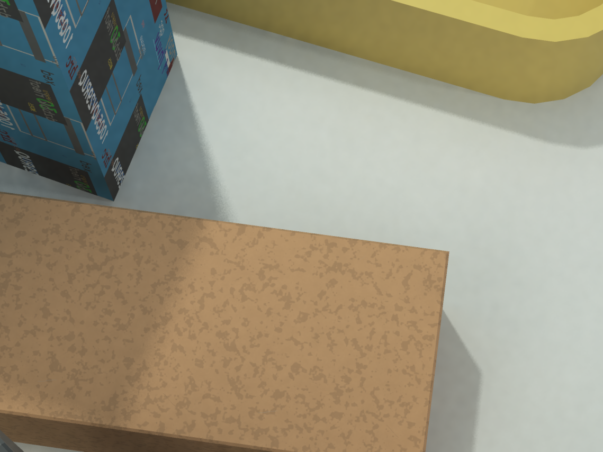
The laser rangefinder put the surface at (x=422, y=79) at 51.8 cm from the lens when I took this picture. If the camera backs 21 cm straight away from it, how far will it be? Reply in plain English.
It works out to 72.8 cm.

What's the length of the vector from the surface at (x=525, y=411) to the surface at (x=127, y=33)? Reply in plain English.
17.2 cm

